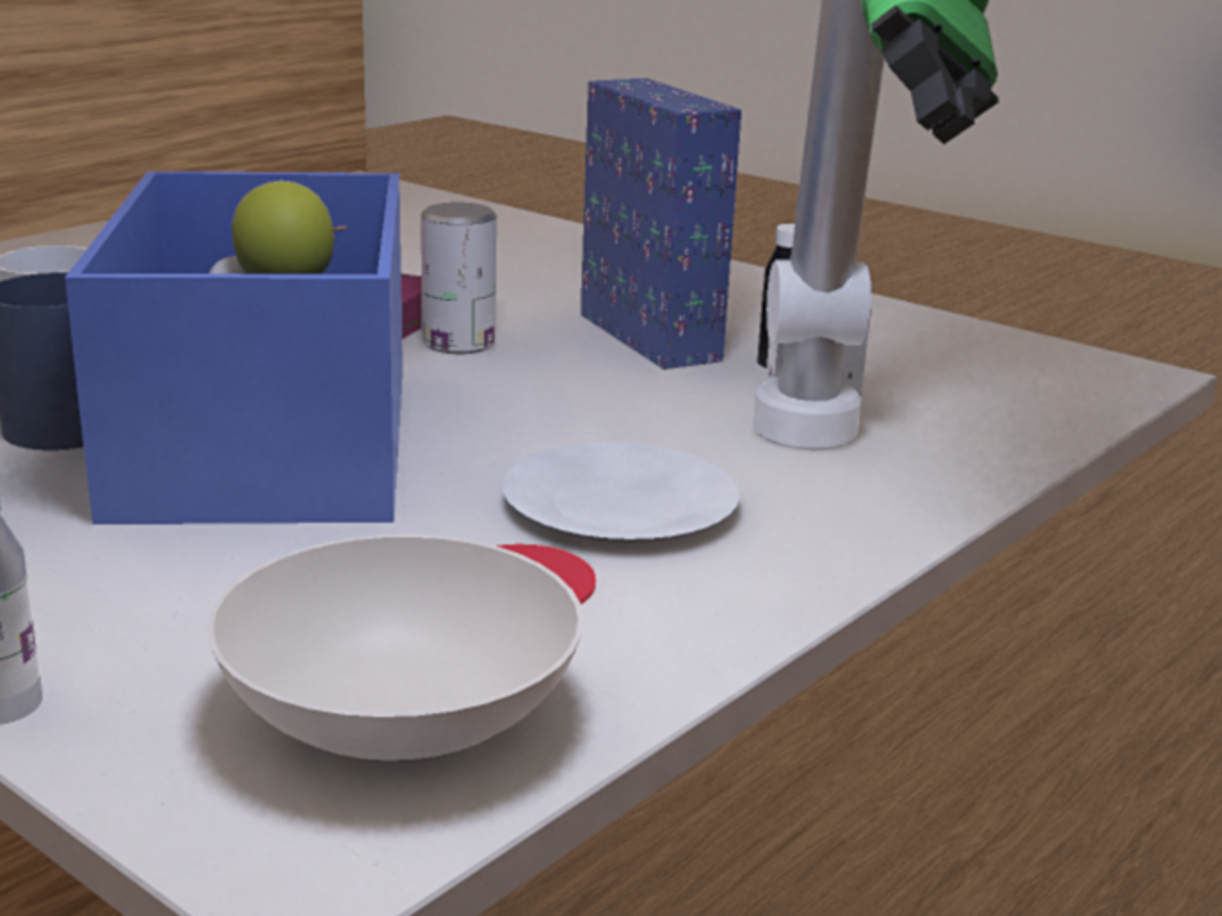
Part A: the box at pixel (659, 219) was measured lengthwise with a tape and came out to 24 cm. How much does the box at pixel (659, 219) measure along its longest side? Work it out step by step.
Real span ~ 24.0 cm, as given
No estimate is needed, so the answer is 24.0 cm.
